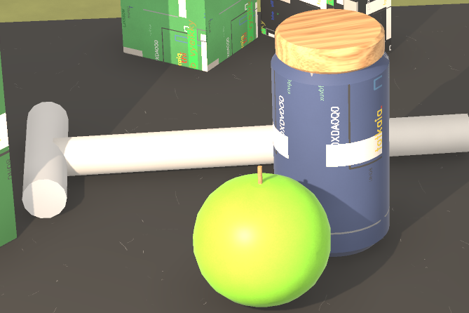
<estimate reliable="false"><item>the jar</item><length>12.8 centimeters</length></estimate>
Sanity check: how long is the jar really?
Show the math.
Depth ≈ 115.9 cm
Opposite edges: (330, 9), (330, 256)
Size in pixels = 256 - 9 = 247 px
Focal length ≈ 2010 px
Physical size = depth × size in pixels / focal length = 115.9 × 247 / 2010 = 14.2 cm
